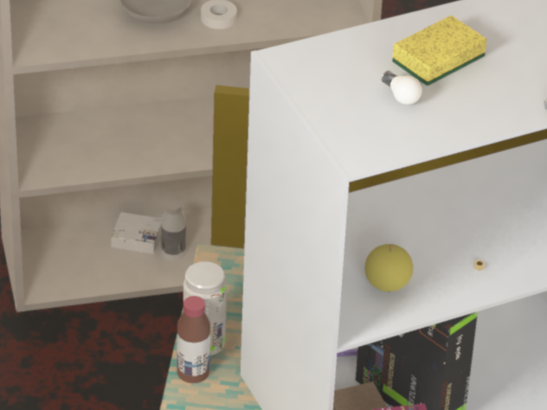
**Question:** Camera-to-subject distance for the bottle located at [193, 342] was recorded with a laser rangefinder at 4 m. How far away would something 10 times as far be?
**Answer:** 40 m.

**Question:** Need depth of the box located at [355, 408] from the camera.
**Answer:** ~3.95 m.

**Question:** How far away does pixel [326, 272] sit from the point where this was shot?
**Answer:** ~3.57 m.

